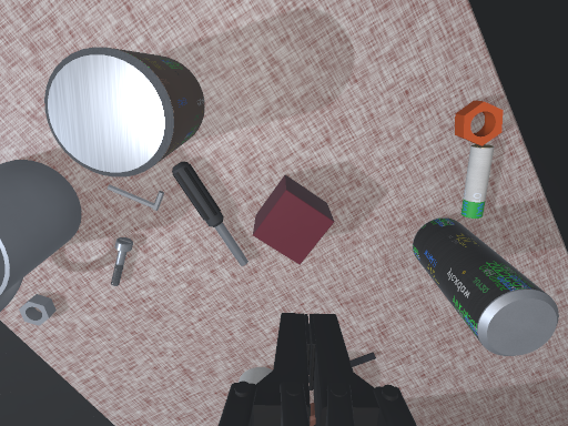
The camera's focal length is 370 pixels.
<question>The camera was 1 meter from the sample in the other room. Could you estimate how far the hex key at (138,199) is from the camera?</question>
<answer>0.342 meters.</answer>
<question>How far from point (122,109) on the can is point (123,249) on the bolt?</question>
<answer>0.174 meters.</answer>
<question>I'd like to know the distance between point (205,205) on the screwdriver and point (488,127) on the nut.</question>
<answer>0.256 meters.</answer>
